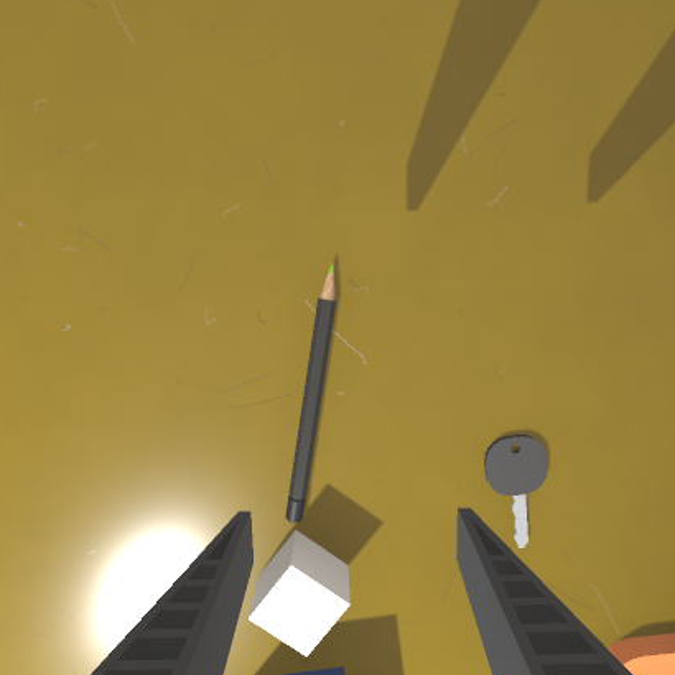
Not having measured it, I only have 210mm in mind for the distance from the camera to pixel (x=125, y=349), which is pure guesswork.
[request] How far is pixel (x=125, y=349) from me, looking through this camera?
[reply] Around 247mm.
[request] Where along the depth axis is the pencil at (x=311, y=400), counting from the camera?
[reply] Estimated at 244mm.
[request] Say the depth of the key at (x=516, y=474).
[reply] 255mm, roughly.
